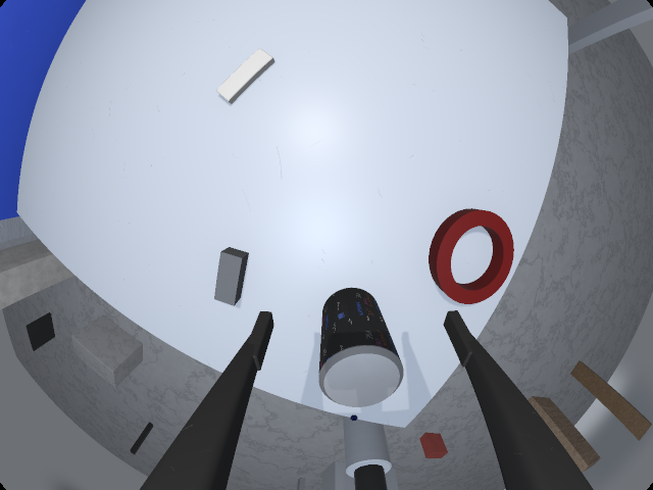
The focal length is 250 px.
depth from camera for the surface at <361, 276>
about 27.8 cm
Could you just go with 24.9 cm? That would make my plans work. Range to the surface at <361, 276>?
about 27.8 cm
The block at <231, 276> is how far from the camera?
about 25.5 cm
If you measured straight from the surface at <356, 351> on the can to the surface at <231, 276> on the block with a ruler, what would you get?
about 15.9 cm
